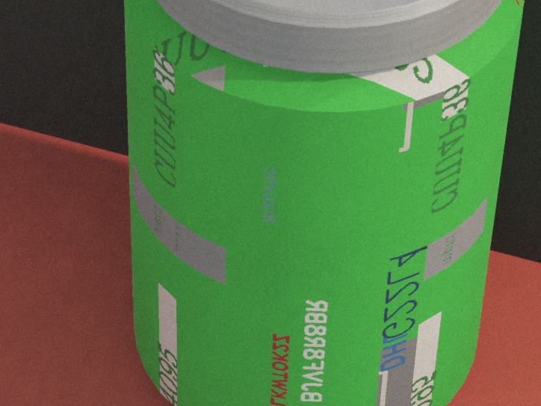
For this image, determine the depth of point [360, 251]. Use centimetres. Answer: Approximately 43.5 centimetres
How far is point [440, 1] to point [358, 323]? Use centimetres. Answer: Approximately 8.1 centimetres
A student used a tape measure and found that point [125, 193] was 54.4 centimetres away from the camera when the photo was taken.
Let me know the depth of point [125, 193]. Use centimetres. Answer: 54.4 centimetres
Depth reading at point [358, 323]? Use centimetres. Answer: Approximately 44.8 centimetres
